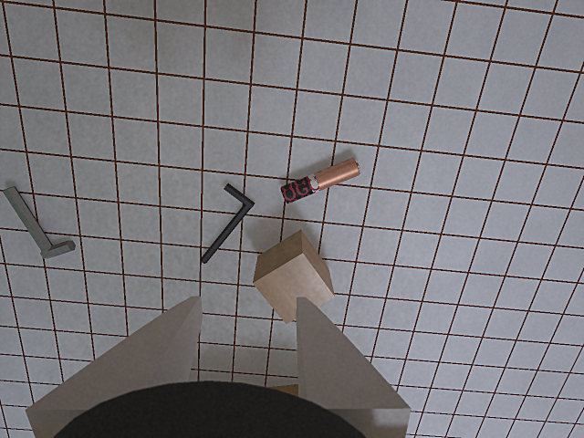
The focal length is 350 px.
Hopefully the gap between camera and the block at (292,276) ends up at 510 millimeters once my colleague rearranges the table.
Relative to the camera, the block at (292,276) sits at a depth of 188 millimeters.
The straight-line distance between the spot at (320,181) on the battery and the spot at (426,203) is 67 millimeters.
